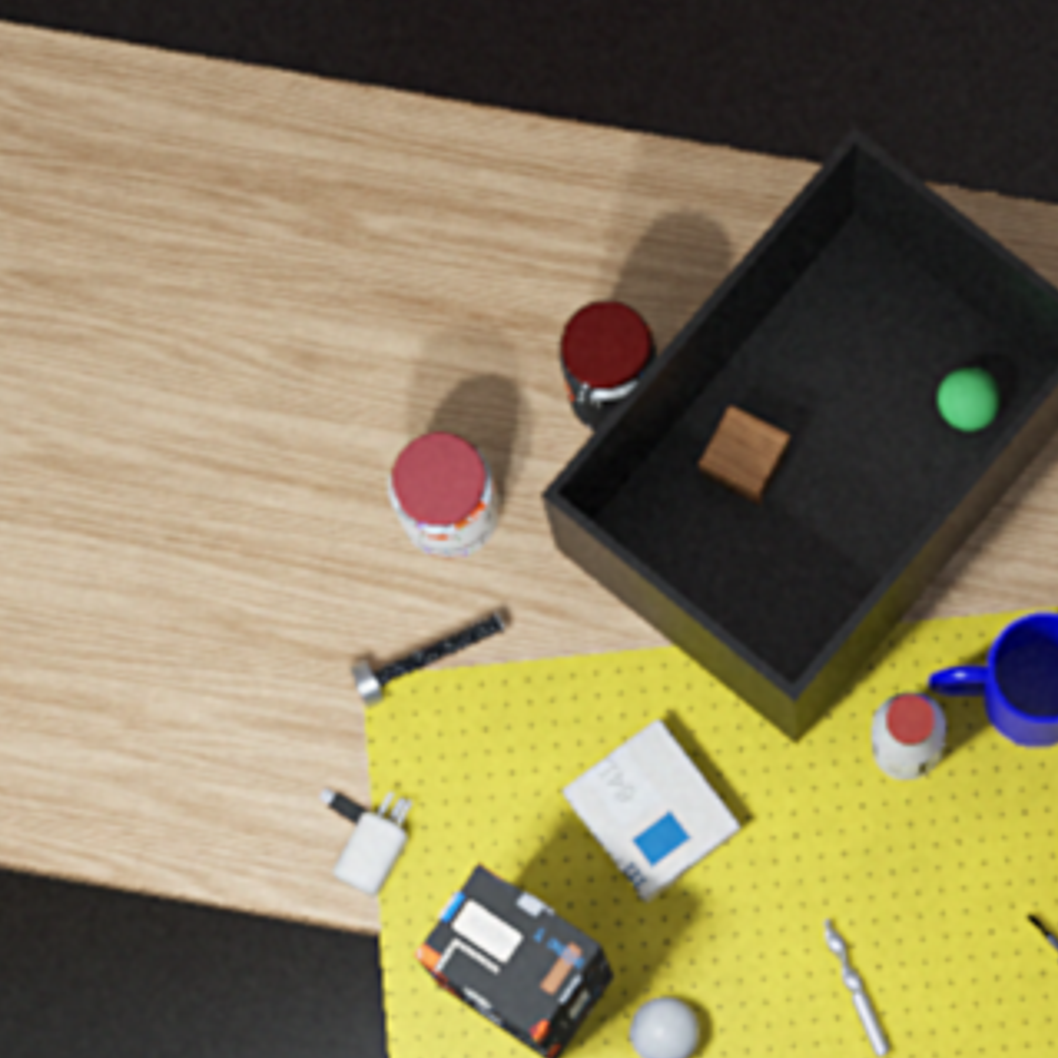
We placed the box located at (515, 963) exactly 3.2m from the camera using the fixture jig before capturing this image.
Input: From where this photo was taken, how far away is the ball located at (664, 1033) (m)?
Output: 3.35m
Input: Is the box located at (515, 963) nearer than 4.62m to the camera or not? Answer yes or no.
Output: Yes
